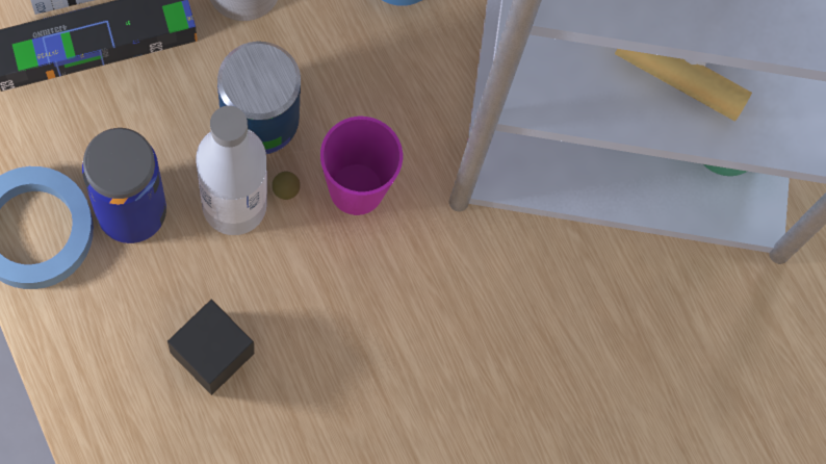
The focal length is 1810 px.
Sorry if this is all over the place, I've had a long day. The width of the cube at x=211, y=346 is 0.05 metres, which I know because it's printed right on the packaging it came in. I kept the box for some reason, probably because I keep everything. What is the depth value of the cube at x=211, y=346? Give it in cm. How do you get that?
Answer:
Physical span = 5.0 cm (as stated)
Edges: (187, 322), (236, 371)
Apparent span = √((236 − 187)² + (371 − 322)²) = 69 px
Distance from the camera = focal length × physical span ÷ apparent span = 1810 × 5.0 ÷ 69 = 131.2 cm
